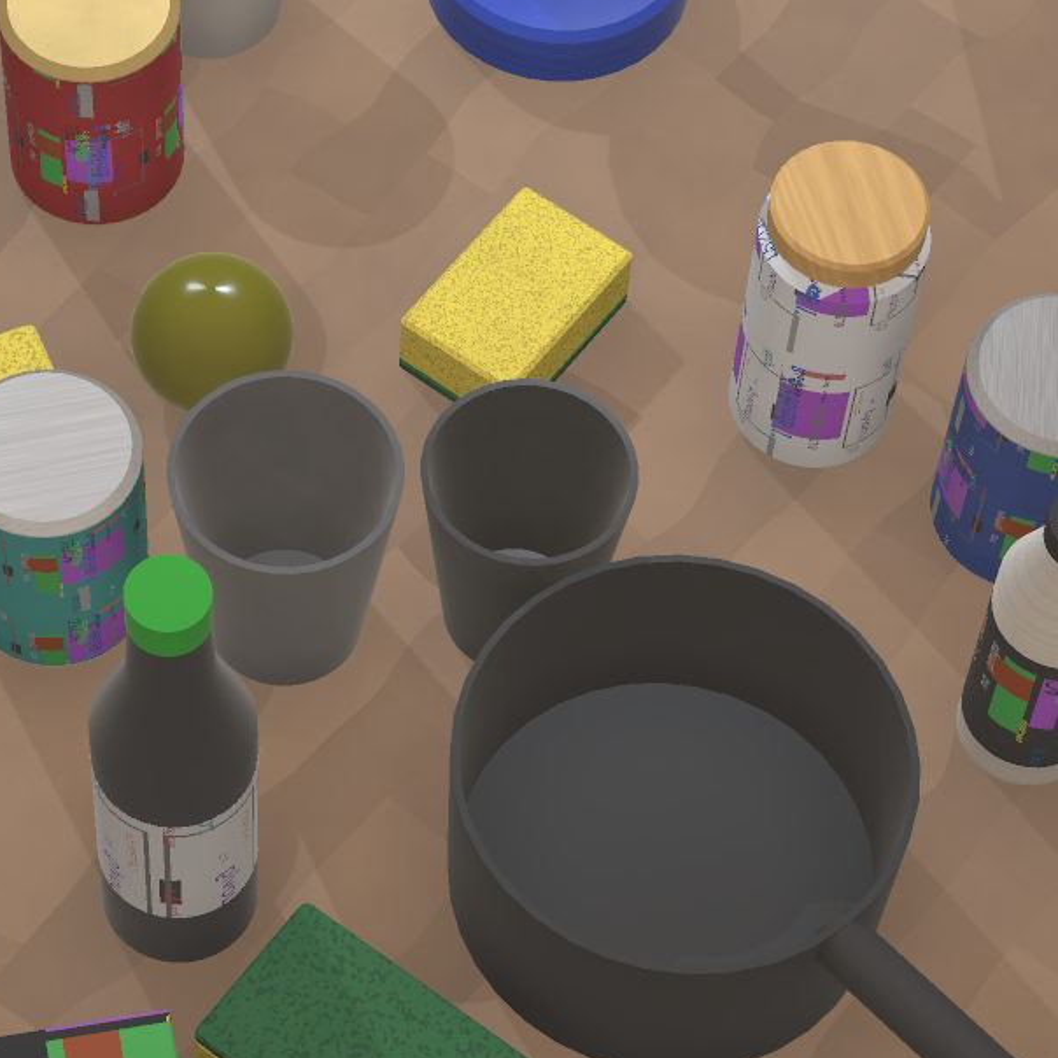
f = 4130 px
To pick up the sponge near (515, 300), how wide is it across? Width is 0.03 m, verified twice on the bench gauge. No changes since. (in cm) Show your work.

Real span = 3.0 cm (given)
Answer: 3.0 cm
